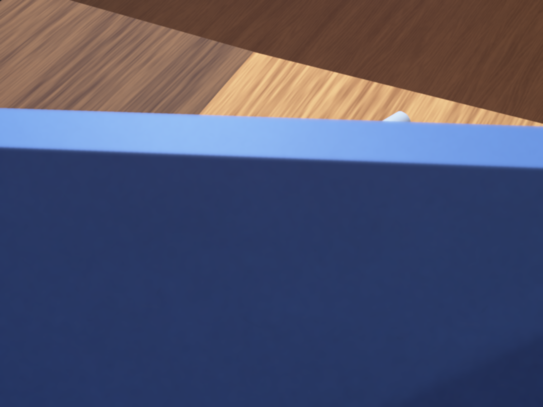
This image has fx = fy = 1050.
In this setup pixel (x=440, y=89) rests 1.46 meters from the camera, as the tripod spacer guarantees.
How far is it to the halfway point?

0.73 meters.

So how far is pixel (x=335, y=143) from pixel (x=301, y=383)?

Approximately 0.07 meters.

